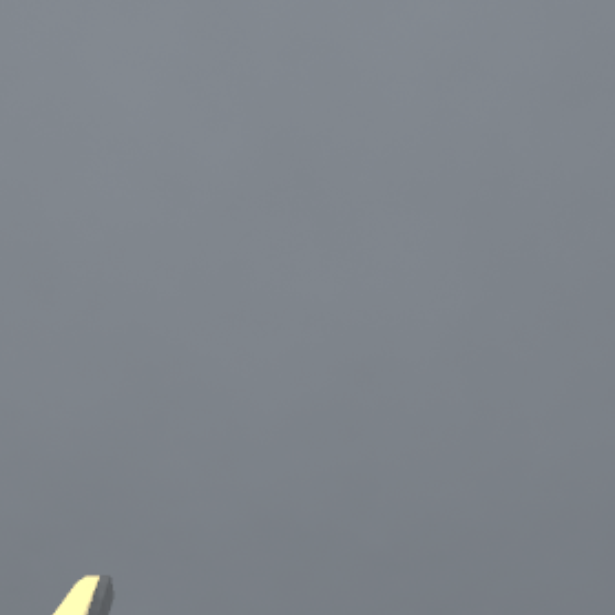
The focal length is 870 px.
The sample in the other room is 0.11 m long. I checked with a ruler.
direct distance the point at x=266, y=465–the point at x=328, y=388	0.03 m
